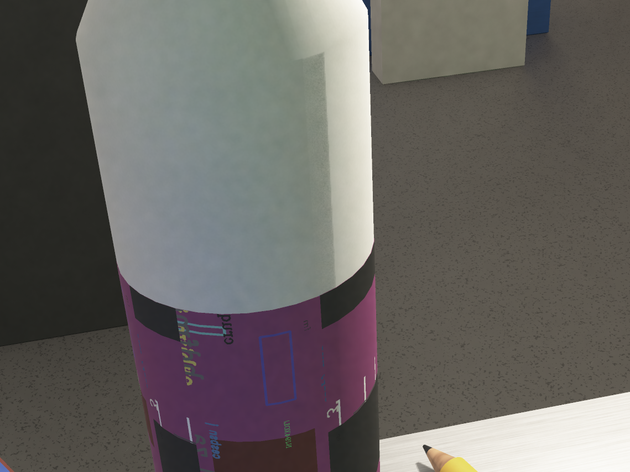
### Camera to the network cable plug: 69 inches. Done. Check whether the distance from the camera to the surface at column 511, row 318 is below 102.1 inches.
Yes

